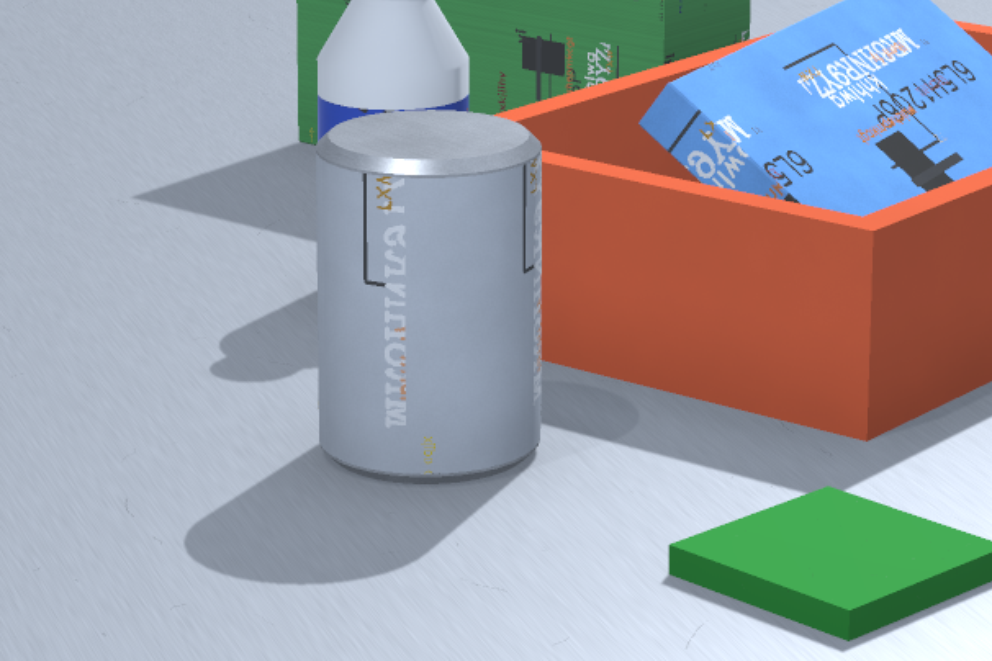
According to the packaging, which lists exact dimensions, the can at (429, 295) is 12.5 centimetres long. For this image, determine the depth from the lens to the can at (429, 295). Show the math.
Actual size ~ 12.5 cm, as given
Edges: (428, 110), (428, 483)
Apparent size = 483 - 110 = 373 px
Focal length ~ 3380 px
Depth = focal length * actual size / apparent size = 3380 * 12.5 / 373 = 113.3 cm
